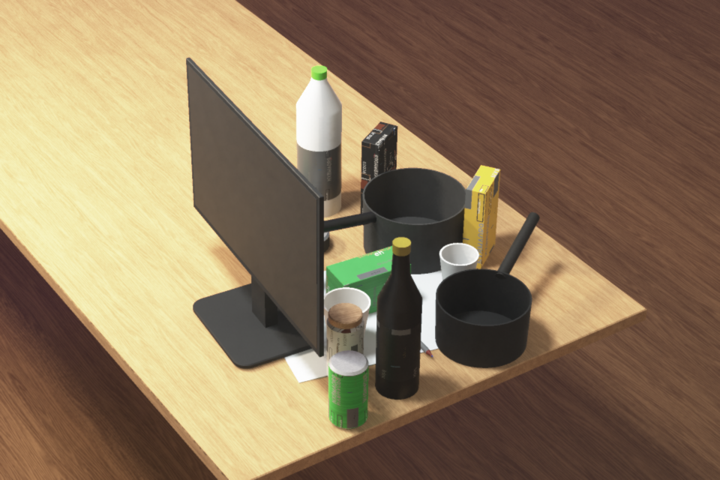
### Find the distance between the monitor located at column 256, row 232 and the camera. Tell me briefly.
The monitor located at column 256, row 232 sits 287 cm from the camera.

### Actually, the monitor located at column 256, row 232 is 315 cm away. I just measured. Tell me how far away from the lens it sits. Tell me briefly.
The distance from the camera to the monitor located at column 256, row 232 is 315 cm.

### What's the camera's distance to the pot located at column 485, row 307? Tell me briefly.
The z-distance from the camera to the pot located at column 485, row 307 is 334 cm.

